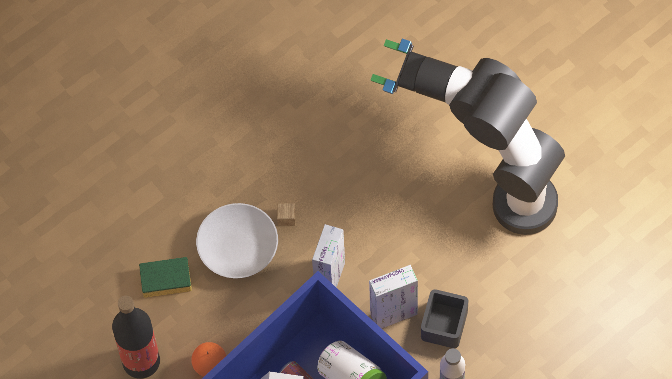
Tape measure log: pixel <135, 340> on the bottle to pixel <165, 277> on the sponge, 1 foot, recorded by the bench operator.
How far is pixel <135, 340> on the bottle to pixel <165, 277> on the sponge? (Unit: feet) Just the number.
1

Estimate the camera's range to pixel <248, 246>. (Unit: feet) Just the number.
19.2

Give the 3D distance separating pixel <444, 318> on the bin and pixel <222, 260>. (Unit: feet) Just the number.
1.8

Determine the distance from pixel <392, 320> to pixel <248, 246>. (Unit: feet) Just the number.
1.3

